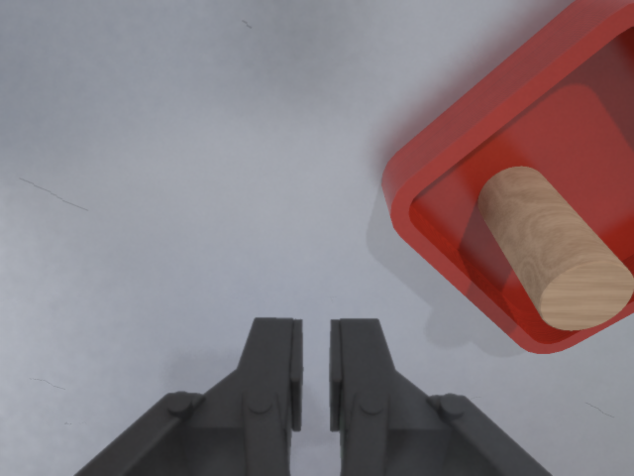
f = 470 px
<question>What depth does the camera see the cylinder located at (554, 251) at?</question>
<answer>Approx. 0.168 m.</answer>
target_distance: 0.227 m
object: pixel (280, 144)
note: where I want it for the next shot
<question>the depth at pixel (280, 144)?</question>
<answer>Approx. 0.211 m.</answer>
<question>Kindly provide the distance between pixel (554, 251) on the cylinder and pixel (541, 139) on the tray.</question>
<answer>Approx. 0.065 m.</answer>
